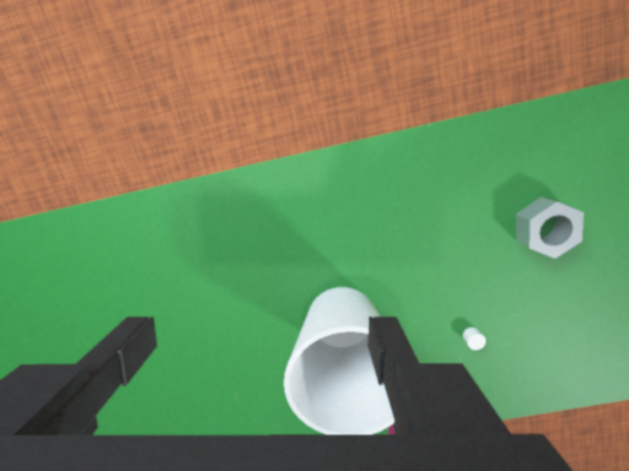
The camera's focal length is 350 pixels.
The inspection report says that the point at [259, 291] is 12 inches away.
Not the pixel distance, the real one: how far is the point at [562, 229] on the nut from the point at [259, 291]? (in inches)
It comes to 9.7 inches.
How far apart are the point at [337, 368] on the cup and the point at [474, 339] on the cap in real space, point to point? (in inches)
It comes to 4.7 inches.
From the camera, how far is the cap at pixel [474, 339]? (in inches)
It's 11.8 inches away.
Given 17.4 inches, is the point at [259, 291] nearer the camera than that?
Yep
